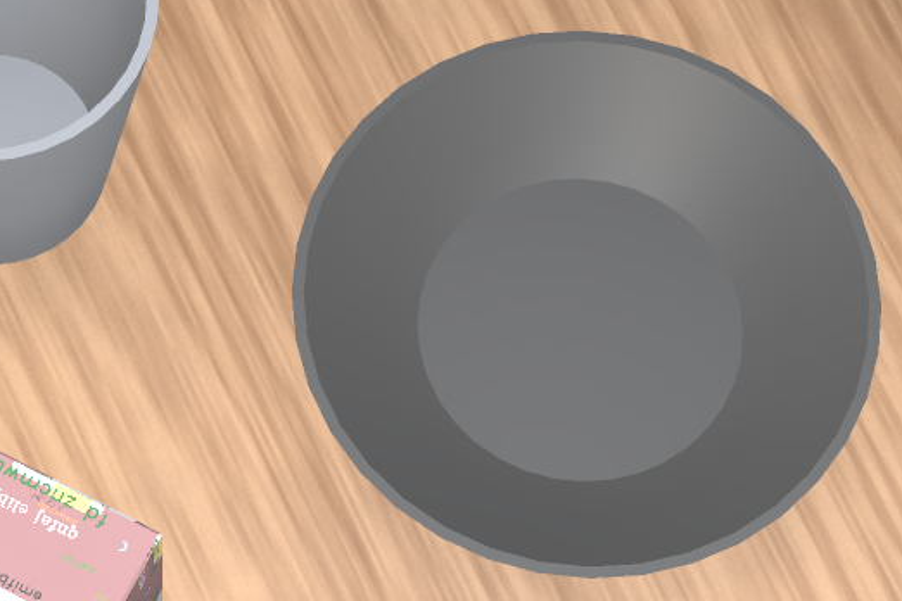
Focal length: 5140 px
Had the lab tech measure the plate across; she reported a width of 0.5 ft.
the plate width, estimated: 0.5 ft
